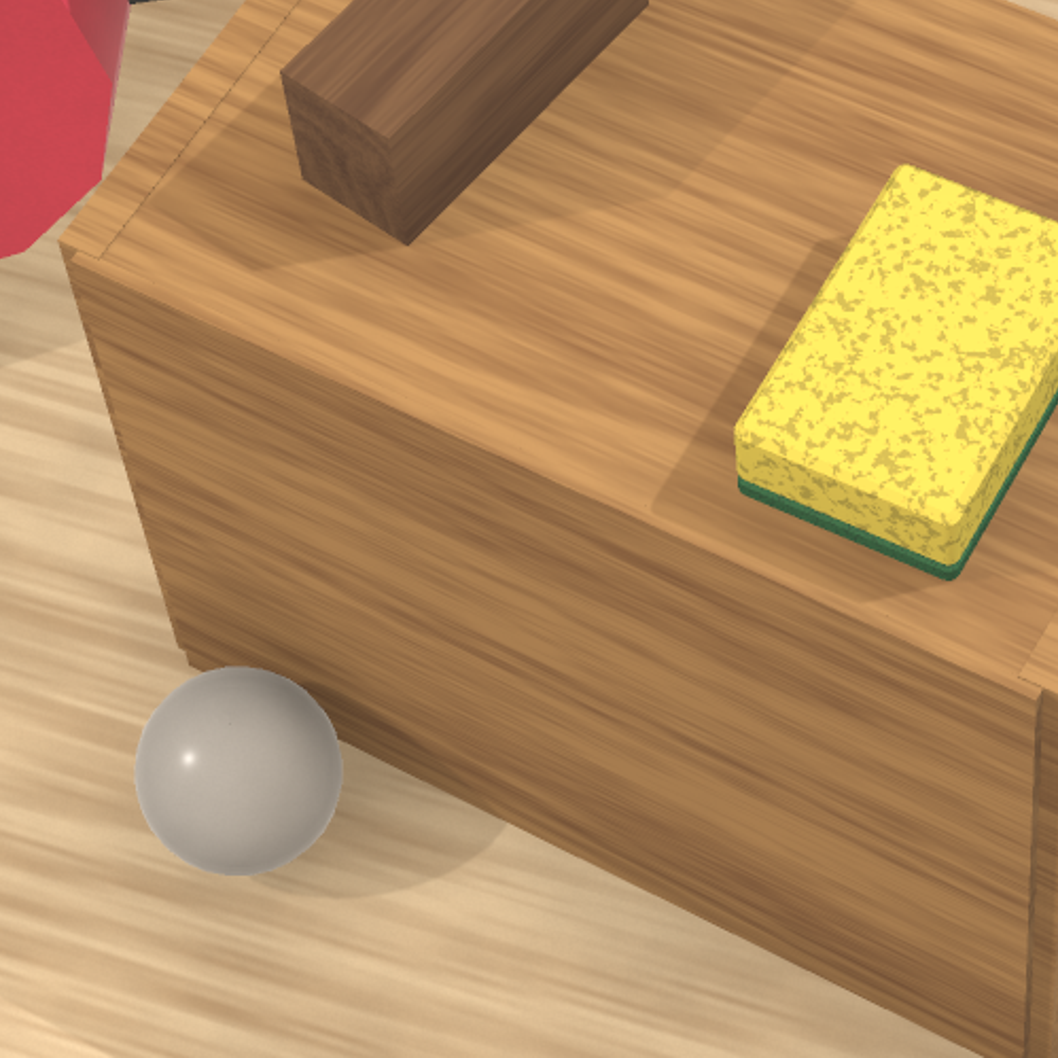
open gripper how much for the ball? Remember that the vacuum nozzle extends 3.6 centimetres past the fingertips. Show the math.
Distance from the camera: about 110.1 cm
Endpoints: (164, 845), (311, 698)
Size in the image = sqrt((311 - 164)^2 + (845 - 698)^2) = 208 px
Focal length: about 4090 px
Physical size = distance from the camera * size in the image / focal length = 110.1 * 208 / 4090 = 5.6 cm
